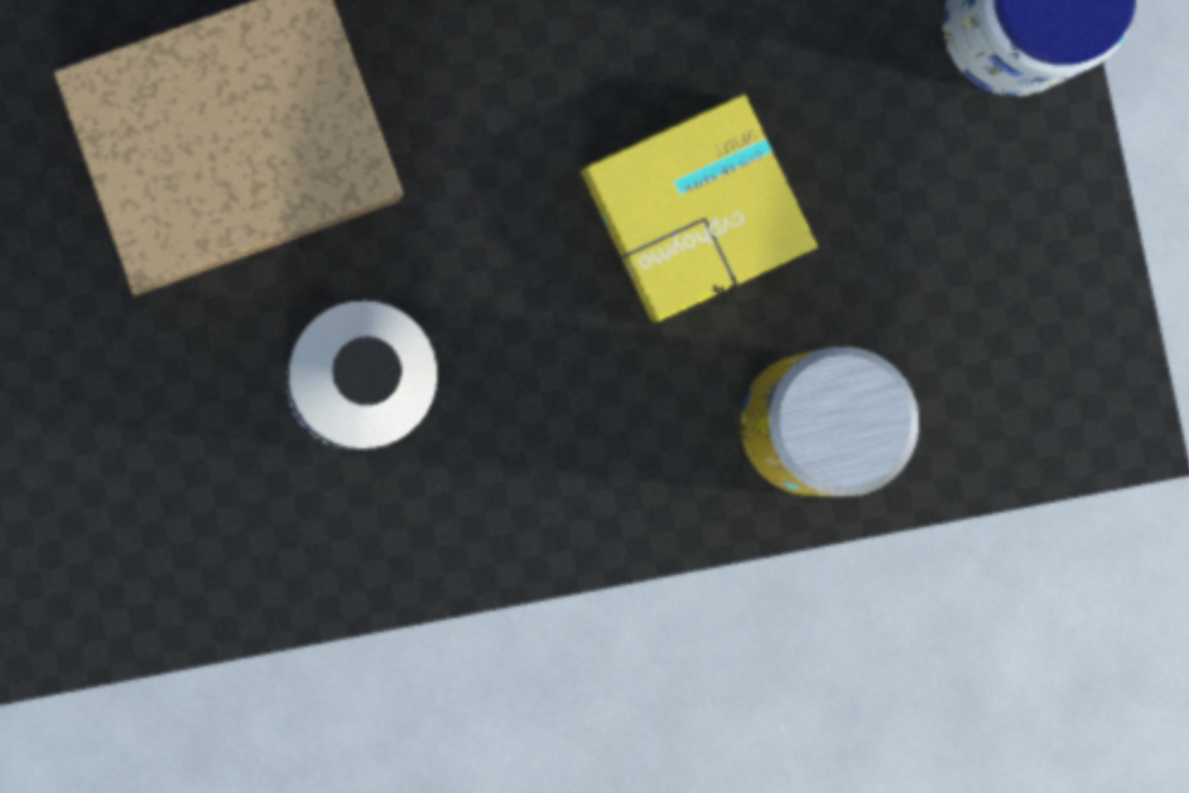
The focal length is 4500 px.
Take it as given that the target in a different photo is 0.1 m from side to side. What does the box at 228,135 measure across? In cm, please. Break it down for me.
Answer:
Distance ≈ 207.7 cm
Edge pixels: (93, 183), (362, 87)
Apparent span = √((362 − 93)² + (183 − 87)²) = 286 px
Physical span = distance × apparent span / focal length = 207.7 × 286 / 4500 = 13.2 cm
